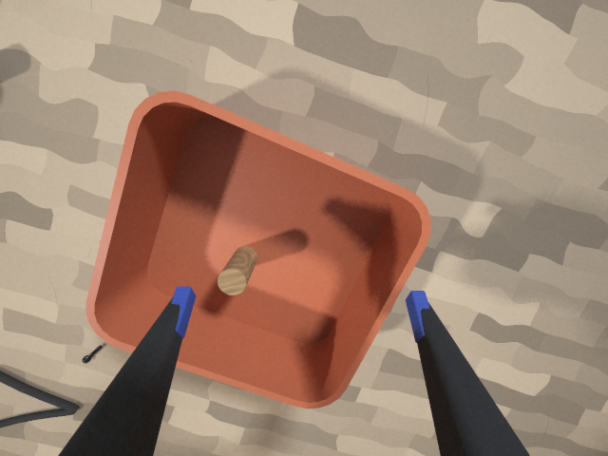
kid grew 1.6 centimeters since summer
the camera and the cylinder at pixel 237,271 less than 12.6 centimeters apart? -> No.
